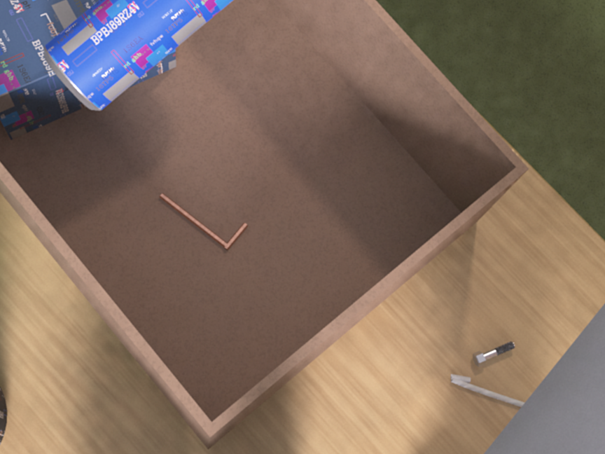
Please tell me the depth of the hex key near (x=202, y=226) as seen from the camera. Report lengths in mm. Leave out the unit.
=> 693
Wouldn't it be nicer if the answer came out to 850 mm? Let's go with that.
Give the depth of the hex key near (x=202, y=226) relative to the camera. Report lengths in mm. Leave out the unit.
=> 693
